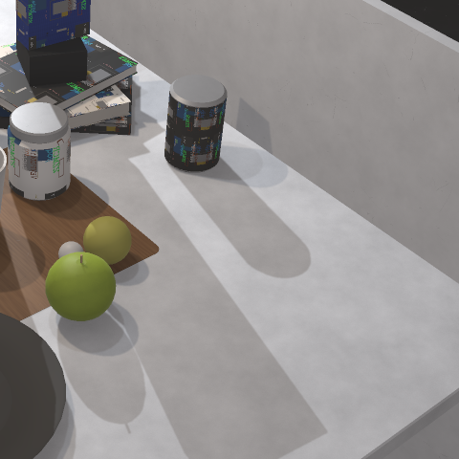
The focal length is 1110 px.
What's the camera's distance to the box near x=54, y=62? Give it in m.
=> 1.48
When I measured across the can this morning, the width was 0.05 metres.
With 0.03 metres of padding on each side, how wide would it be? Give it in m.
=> 0.11
